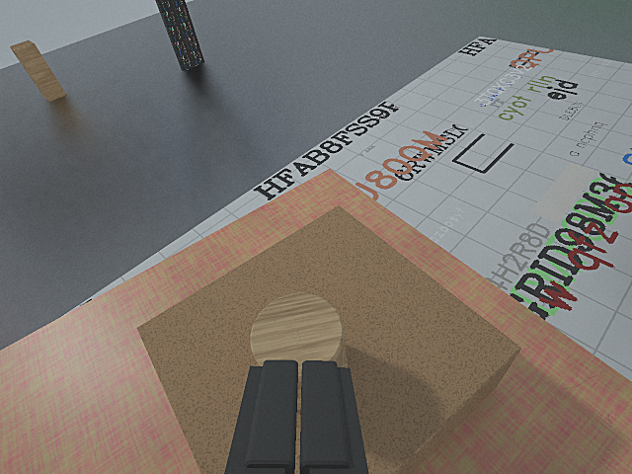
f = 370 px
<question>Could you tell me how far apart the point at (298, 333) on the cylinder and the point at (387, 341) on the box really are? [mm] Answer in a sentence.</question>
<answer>Between the point at (298, 333) on the cylinder and the point at (387, 341) on the box, the distance is 58 mm.</answer>
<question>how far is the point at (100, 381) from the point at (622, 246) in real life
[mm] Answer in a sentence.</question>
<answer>A string stretched from the point at (622, 246) to the point at (100, 381) would measure 393 mm.</answer>
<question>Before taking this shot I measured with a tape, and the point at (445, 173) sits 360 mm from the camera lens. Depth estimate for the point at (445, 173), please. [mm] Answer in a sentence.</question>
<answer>The distance between the lens and the point at (445, 173) is 360 mm.</answer>
